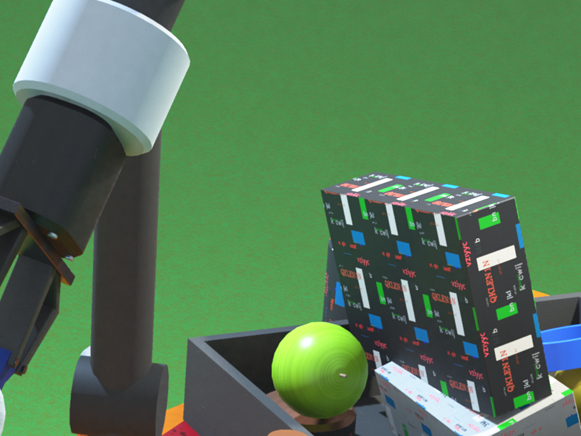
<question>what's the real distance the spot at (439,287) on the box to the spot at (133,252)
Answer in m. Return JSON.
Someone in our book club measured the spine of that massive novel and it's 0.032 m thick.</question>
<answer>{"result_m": 0.314}</answer>
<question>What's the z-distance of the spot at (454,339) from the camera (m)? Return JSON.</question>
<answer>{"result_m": 1.765}</answer>
